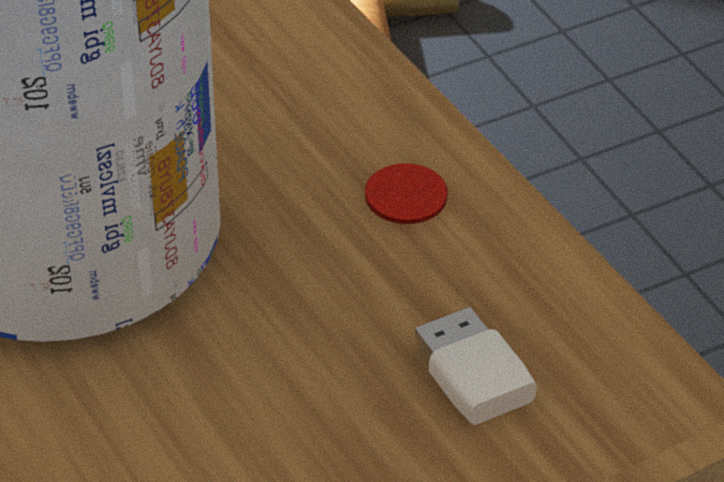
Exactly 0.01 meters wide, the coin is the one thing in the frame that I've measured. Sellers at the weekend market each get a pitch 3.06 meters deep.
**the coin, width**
0.01 meters.

